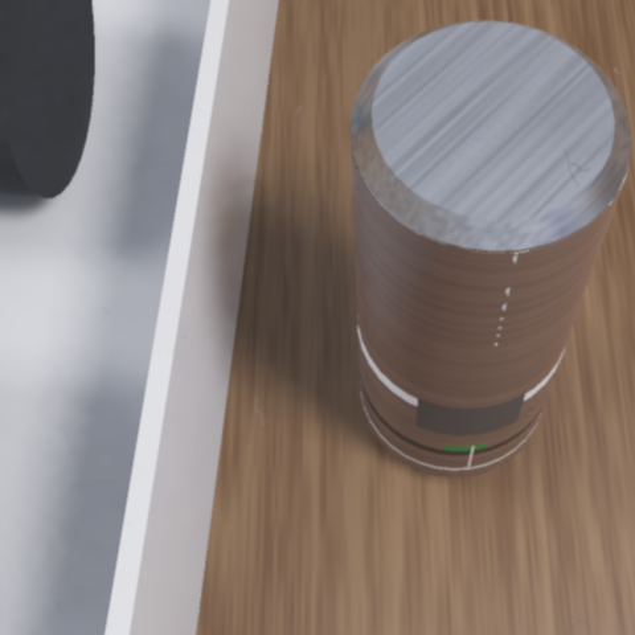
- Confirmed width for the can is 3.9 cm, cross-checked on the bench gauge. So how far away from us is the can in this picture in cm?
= 15
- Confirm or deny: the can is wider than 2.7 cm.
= yep
